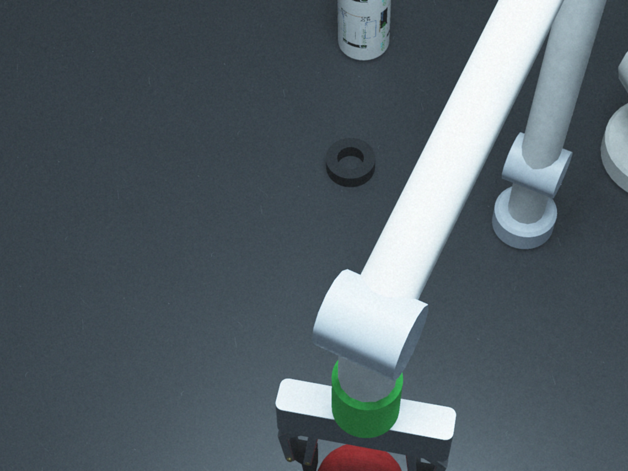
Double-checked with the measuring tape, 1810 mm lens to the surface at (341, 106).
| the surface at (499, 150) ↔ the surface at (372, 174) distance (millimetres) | 202 |
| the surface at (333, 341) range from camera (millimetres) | 928 |
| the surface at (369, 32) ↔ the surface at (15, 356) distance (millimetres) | 730 |
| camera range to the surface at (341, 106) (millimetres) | 1810 |
